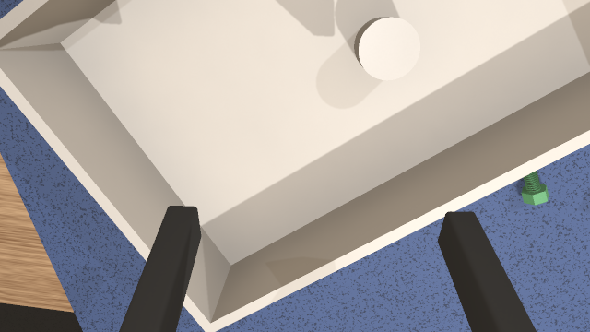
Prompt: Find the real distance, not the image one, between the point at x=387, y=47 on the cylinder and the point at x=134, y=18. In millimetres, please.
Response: 139mm.

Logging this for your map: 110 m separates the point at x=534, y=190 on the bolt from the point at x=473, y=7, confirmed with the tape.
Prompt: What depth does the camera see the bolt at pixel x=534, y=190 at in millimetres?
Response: 247mm.

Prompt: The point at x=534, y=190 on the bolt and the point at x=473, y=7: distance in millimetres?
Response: I think there's been a mix-up: it looks like 110mm, not 110 m.

